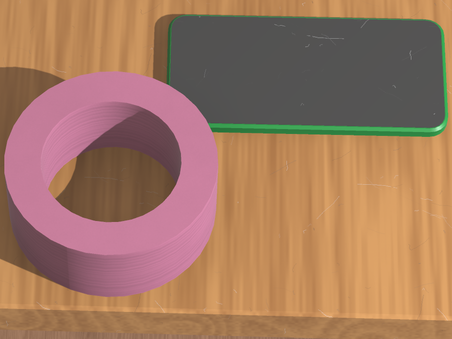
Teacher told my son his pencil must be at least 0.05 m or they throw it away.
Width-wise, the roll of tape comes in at 0.11 m.
